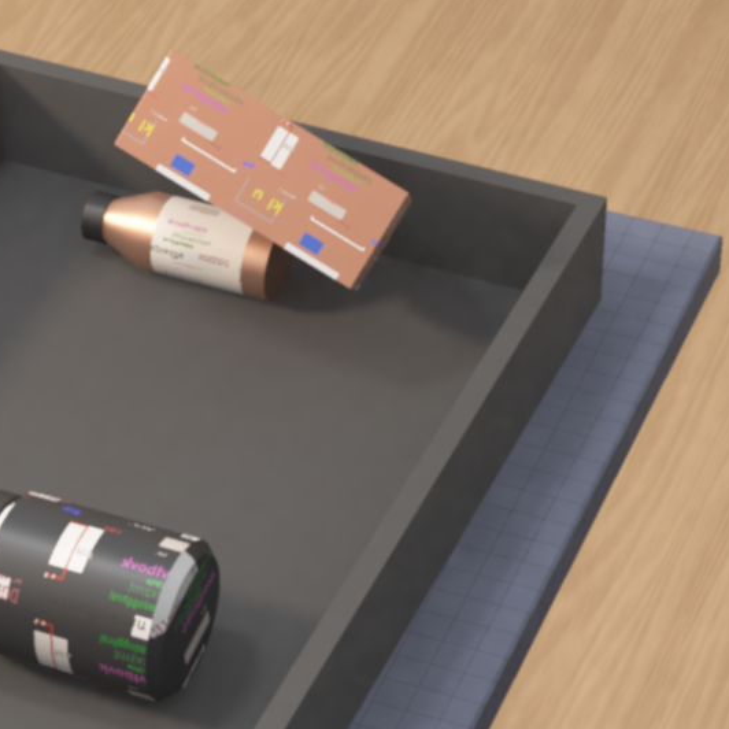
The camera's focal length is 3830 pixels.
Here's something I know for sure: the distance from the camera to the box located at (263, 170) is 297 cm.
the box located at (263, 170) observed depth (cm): 297
